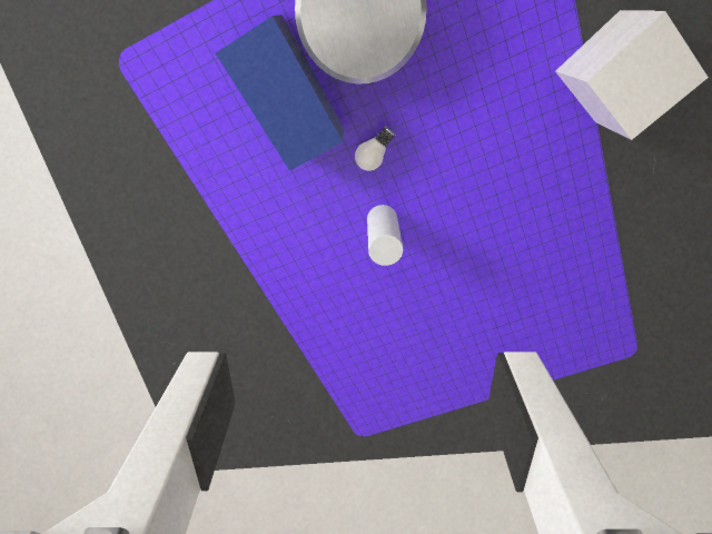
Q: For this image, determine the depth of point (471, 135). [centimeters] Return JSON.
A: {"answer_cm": 36.5}
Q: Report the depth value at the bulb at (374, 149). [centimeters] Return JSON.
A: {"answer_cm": 35.2}
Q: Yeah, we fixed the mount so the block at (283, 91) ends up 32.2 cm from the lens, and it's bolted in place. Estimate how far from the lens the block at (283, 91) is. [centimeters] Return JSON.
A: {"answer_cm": 32.2}
